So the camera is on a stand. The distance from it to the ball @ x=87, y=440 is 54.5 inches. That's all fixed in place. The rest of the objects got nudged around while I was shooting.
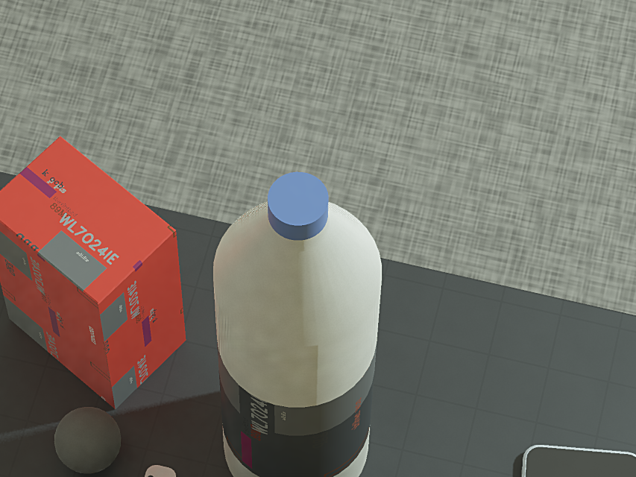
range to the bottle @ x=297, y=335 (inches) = 47.1
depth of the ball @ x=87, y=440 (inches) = 54.5
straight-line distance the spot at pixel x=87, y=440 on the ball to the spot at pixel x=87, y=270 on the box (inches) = 4.9
